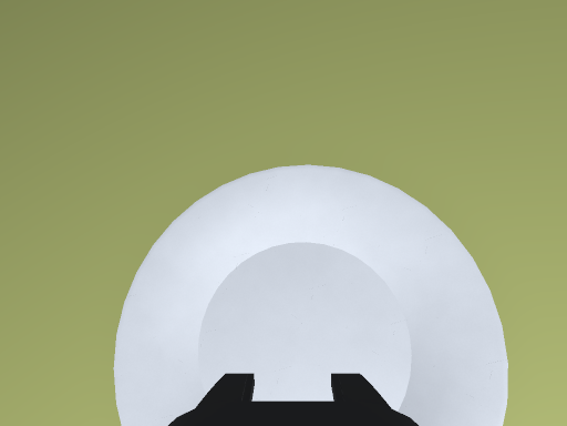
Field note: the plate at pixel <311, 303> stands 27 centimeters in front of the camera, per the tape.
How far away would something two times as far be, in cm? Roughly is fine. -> 54 centimeters
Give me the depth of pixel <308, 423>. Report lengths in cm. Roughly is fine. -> approx. 8 centimeters
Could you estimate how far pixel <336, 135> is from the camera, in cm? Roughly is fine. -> approx. 30 centimeters
